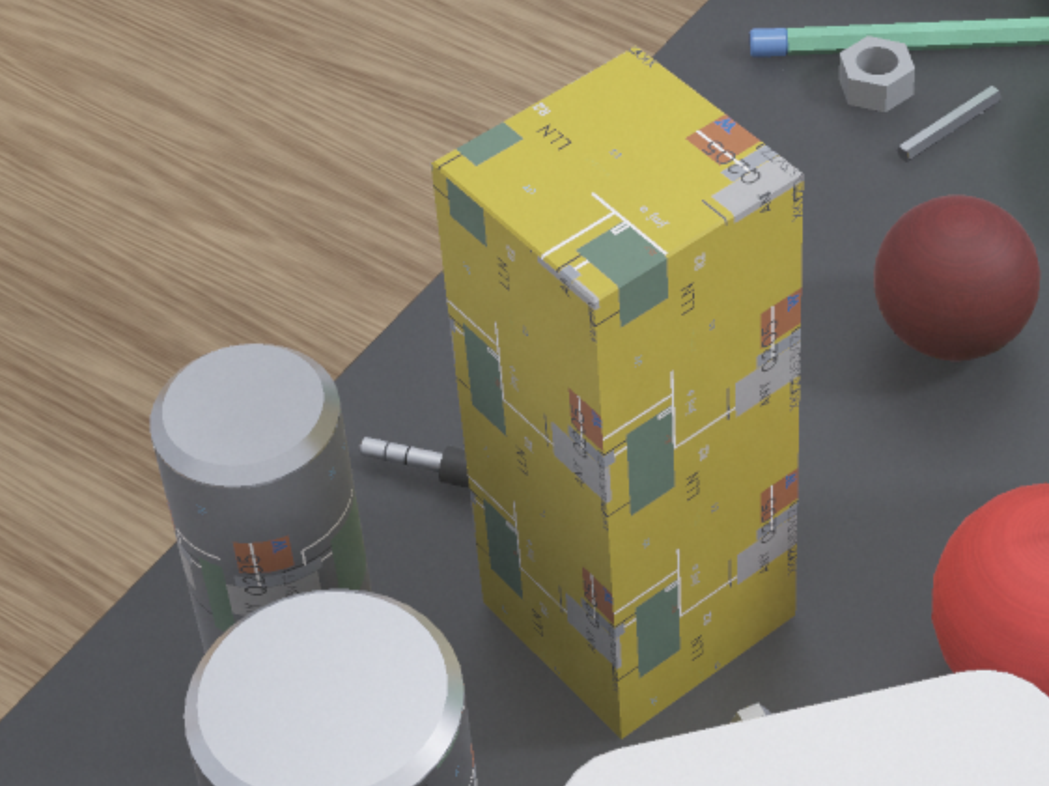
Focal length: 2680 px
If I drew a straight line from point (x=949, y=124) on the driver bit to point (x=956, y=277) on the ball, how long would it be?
5.1 inches
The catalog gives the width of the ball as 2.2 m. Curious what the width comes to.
Roughly 2.2 inches. The 2.2 m figure must have the wrong number or unit.
